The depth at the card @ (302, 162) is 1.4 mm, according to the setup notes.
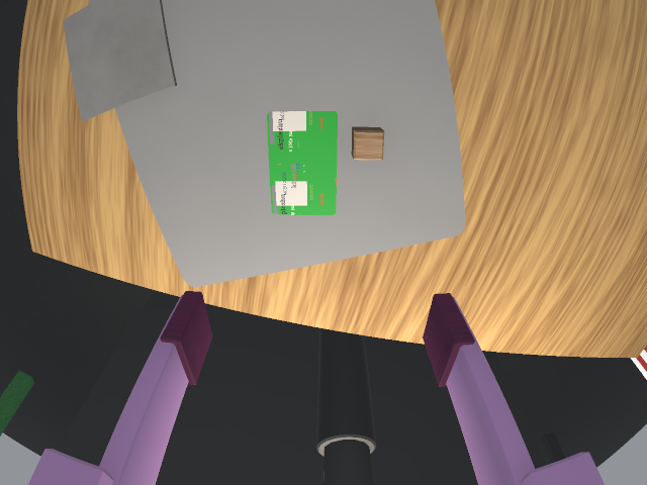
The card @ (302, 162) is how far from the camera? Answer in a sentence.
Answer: I think there's been a mix-up: it looks like 255 mm, not 1.4 mm.
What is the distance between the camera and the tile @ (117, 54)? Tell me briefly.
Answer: Close to 205 mm.
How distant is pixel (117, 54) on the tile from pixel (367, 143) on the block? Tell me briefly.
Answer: Roughly 220 mm in a straight line.
